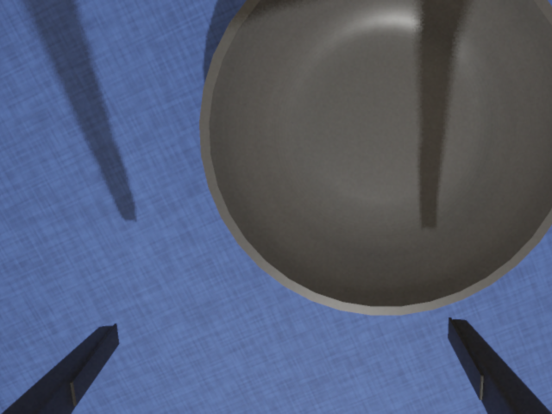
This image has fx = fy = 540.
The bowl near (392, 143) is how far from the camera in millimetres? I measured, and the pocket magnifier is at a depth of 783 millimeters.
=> 179 millimeters
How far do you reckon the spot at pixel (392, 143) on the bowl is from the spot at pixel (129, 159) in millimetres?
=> 91 millimeters
